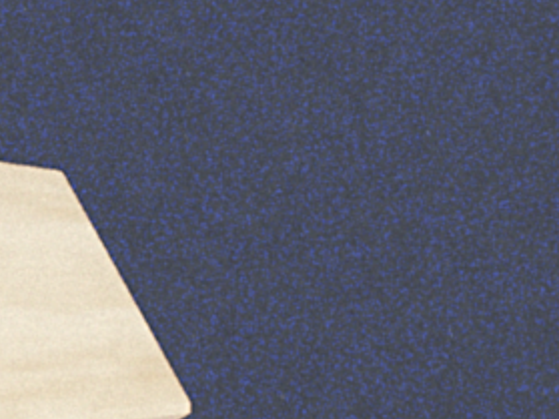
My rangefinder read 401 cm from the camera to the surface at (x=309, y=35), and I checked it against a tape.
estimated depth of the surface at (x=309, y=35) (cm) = 401
